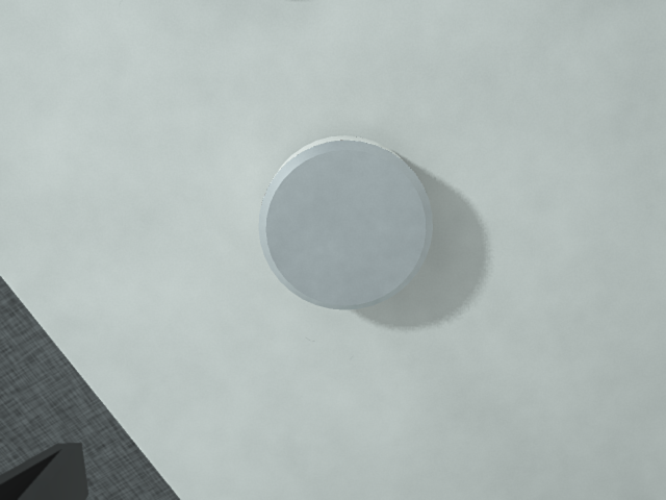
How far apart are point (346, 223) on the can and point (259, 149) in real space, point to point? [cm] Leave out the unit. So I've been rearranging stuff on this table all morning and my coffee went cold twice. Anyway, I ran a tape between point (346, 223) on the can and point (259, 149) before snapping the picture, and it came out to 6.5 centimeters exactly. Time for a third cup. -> 6.5
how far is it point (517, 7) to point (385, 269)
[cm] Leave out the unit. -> 14.4
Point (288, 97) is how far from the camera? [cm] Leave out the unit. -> 29.2
